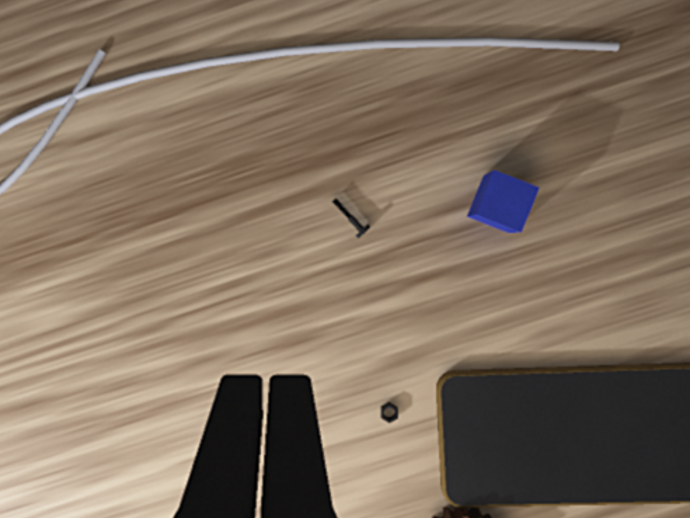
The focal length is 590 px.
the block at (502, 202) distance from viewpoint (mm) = 321
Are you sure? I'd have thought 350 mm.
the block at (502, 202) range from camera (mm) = 321
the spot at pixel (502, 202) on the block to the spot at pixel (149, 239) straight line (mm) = 203
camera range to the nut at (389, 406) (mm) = 344
